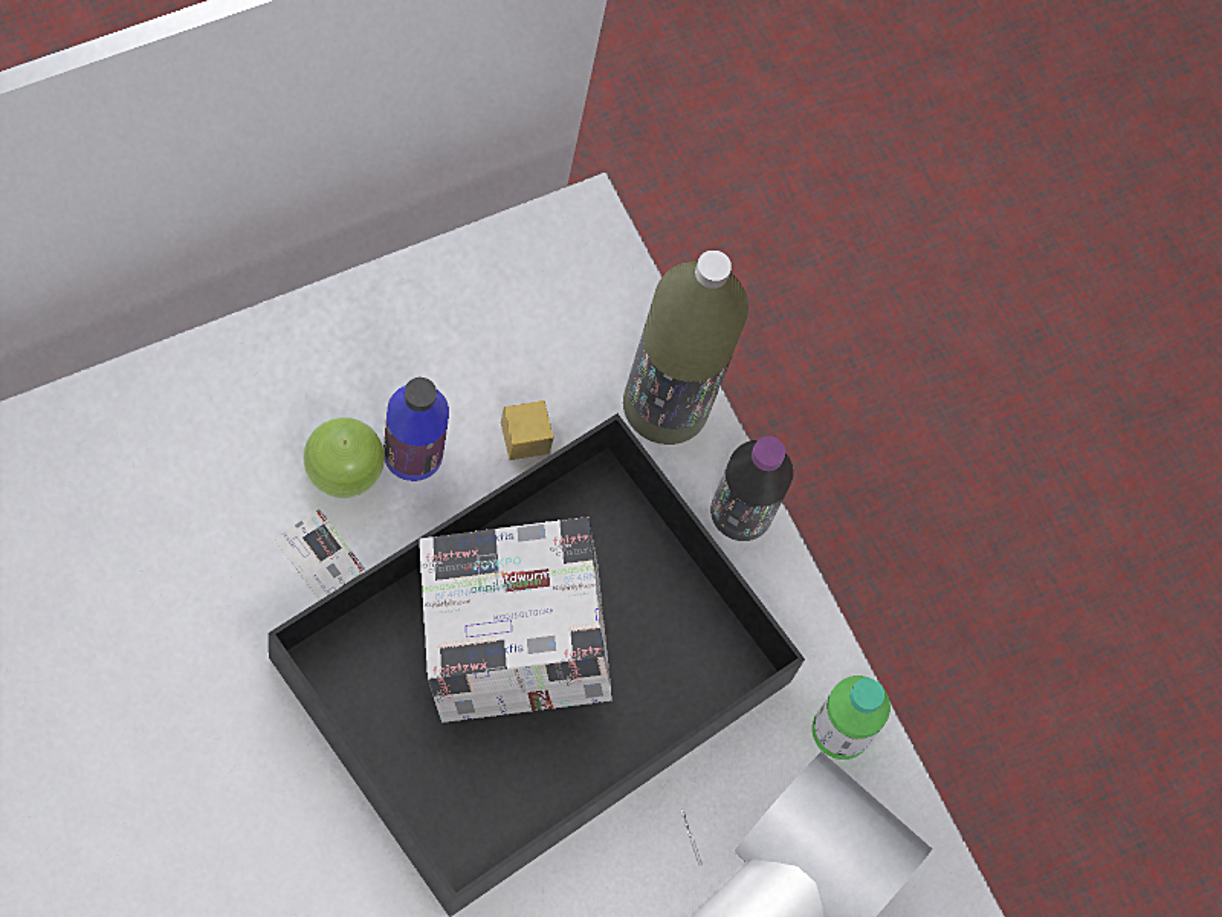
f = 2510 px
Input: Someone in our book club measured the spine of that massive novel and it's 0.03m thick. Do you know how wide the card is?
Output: Approximately 0.05m.
